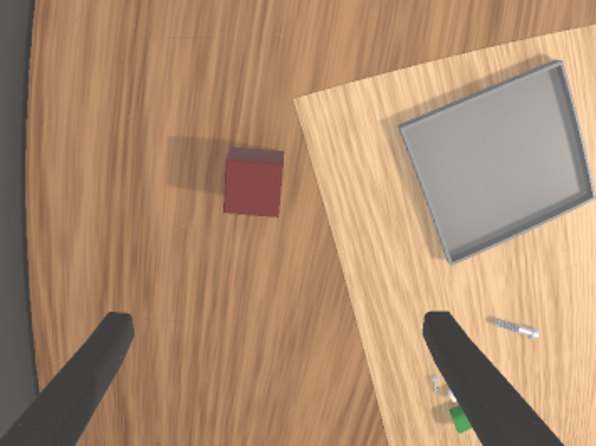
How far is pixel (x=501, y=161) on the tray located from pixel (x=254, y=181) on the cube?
~21.8 cm

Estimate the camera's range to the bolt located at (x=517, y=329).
~48.3 cm

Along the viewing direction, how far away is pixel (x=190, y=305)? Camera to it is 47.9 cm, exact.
47.9 cm

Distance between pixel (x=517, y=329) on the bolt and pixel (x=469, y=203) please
~15.1 cm

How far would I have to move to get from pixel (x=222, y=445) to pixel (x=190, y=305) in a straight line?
~19.1 cm

